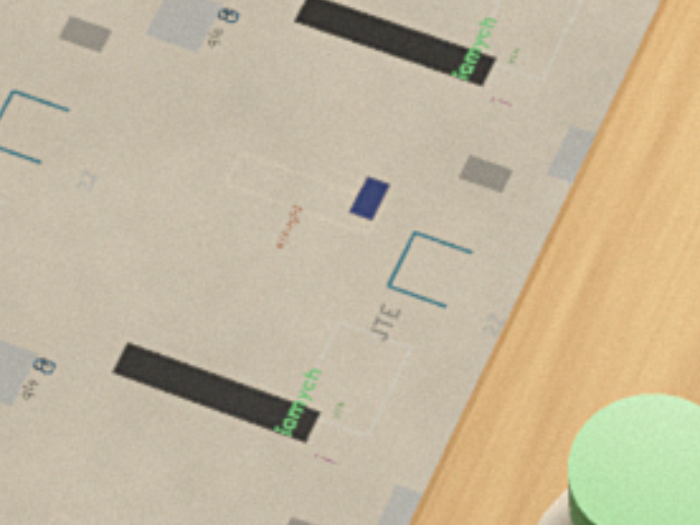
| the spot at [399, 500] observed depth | 189.4 cm |
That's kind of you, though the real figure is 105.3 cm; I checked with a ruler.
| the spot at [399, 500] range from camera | 105.3 cm |
